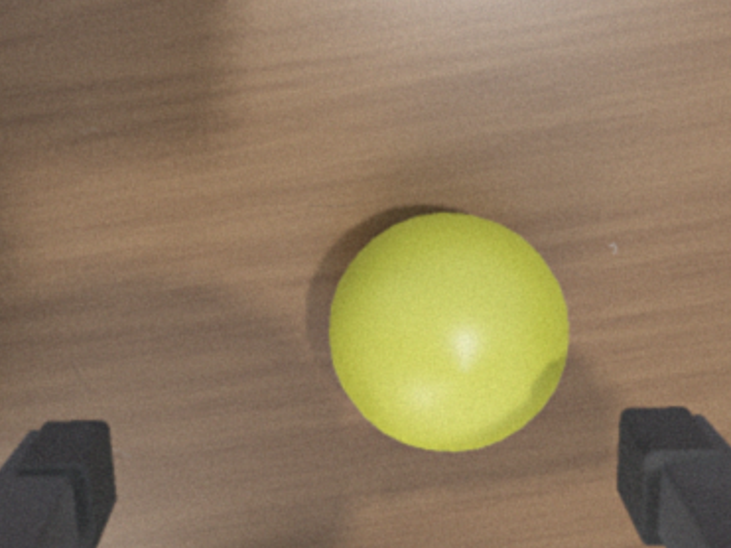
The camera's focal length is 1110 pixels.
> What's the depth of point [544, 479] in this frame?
23.6cm.
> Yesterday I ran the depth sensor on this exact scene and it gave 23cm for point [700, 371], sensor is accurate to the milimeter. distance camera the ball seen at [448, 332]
18cm.
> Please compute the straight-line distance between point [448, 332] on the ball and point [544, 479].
7cm.
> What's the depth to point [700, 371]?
23cm.
